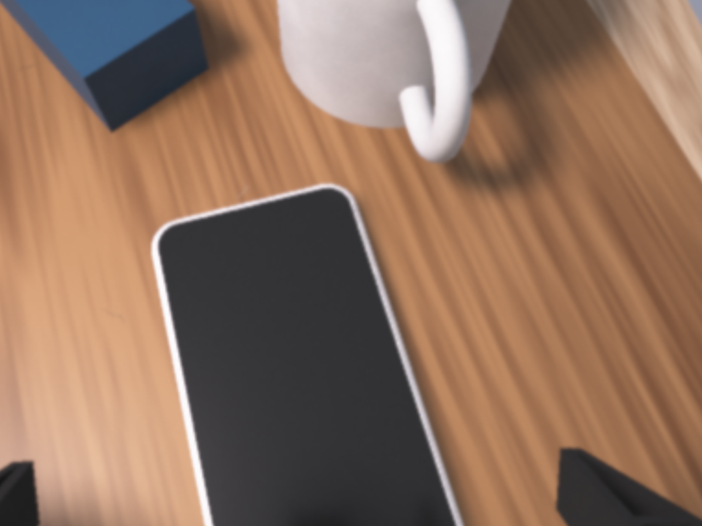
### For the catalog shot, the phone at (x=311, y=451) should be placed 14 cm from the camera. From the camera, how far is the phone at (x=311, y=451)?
19.2 cm

